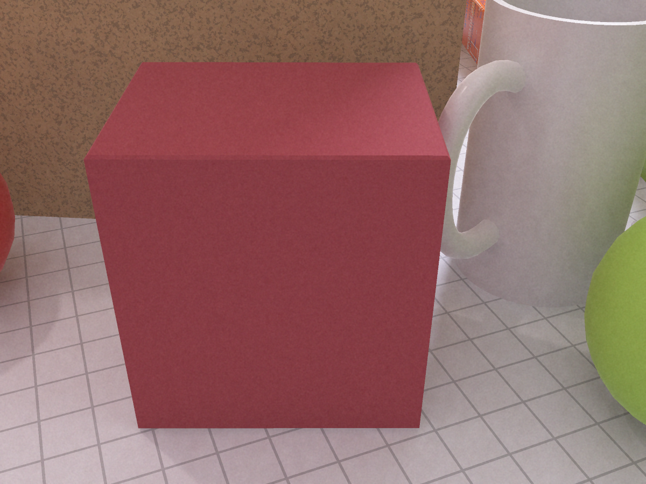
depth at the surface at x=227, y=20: 10.7 inches
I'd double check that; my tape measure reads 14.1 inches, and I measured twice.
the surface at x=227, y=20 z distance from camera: 14.1 inches
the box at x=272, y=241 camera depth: 9.5 inches
